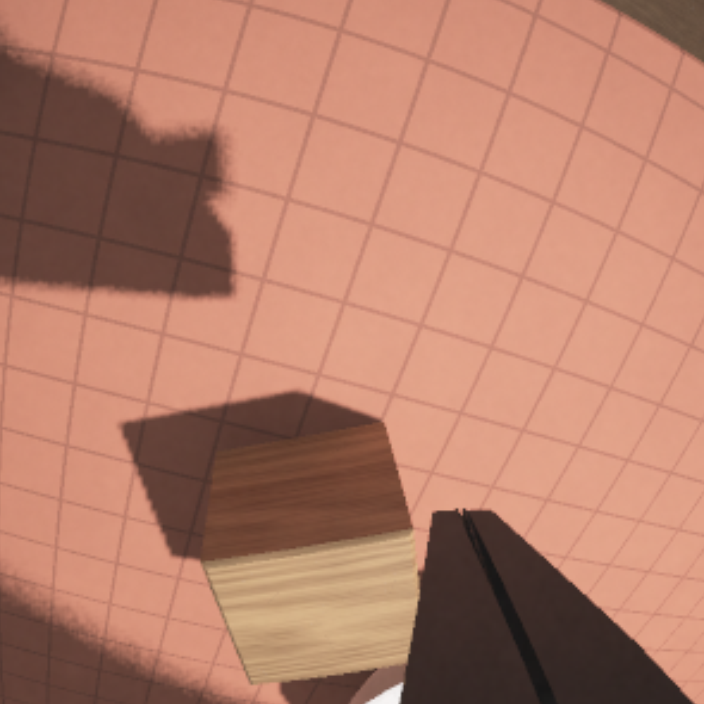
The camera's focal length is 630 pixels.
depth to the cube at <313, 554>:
15 cm.
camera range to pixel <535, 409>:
21 cm.
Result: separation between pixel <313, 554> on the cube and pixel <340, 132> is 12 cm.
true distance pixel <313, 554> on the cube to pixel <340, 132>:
12 cm.
